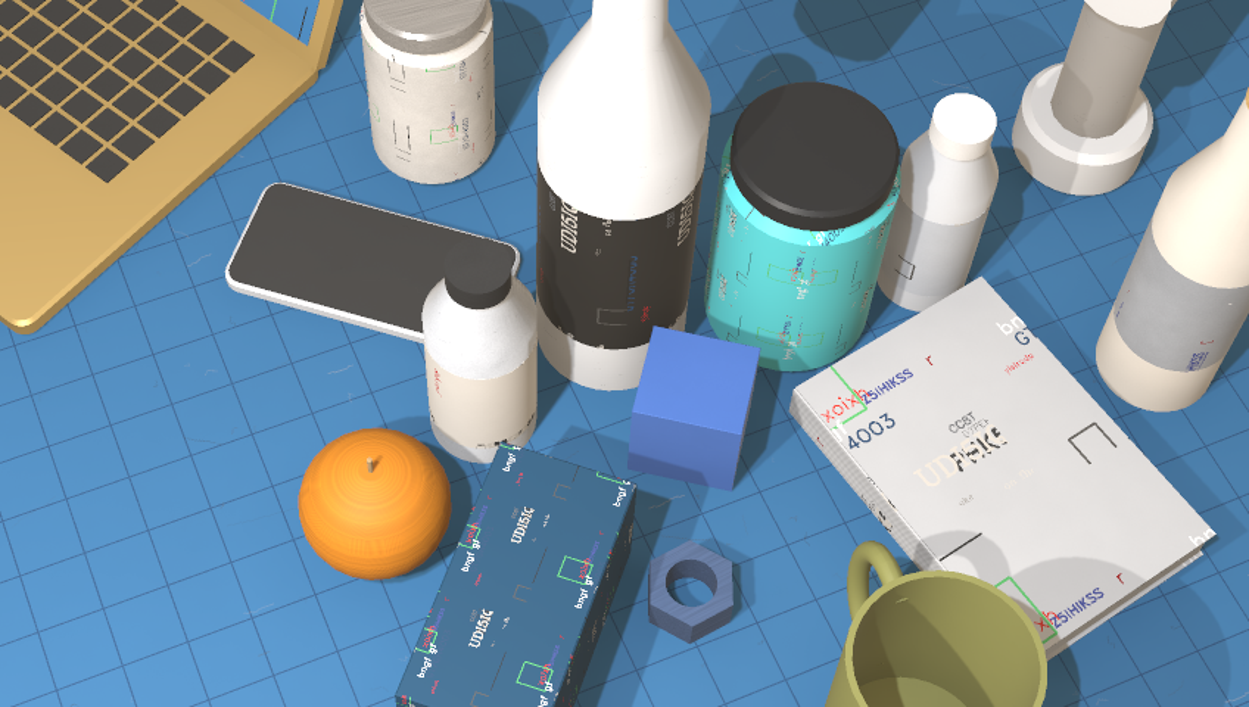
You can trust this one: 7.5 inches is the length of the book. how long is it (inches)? 7.5 inches.
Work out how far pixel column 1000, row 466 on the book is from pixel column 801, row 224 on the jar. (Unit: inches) 6.9 inches.
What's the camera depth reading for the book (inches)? 43.2 inches.
